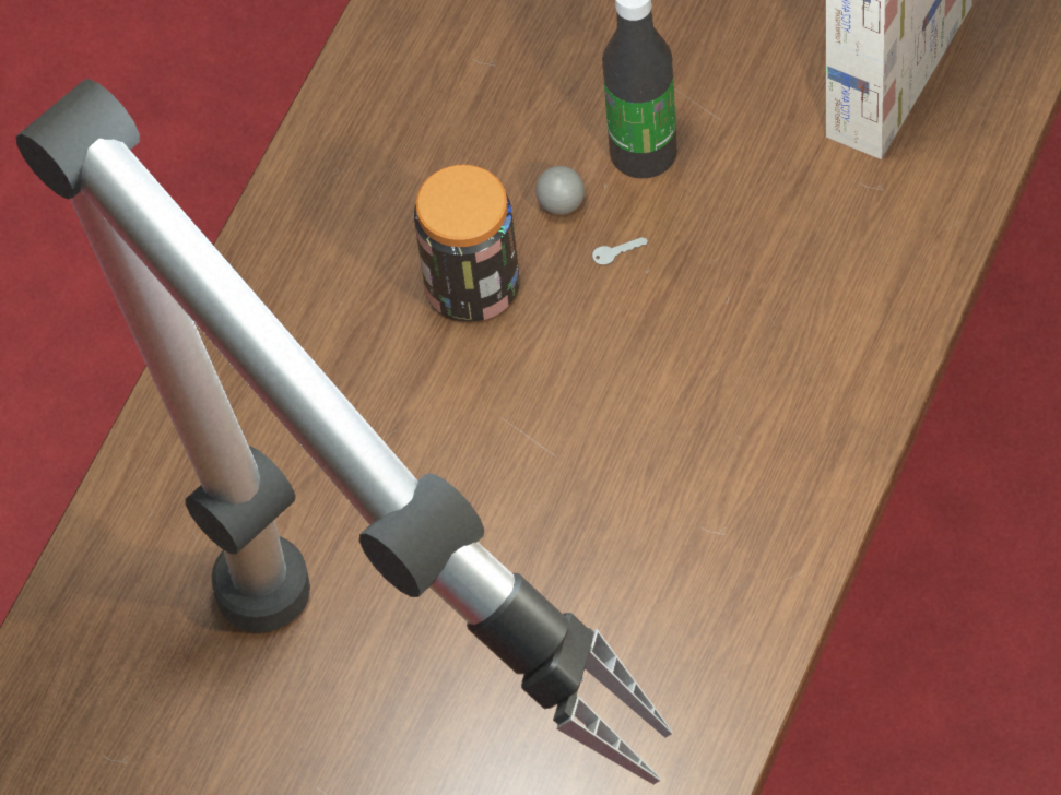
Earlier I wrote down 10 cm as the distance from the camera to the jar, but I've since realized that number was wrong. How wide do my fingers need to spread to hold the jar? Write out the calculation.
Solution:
Distance from the camera ~ 341.5 cm
Endpoints: (418, 248), (514, 237)
Size in pixels = sqrt((514 - 418)**2 + (248 - 237)**2) = 97 px
Focal length ~ 4060 px
Physical size = distance from the camera * size in pixels / focal length = 341.5 * 97 / 4060 = 8.2 cm
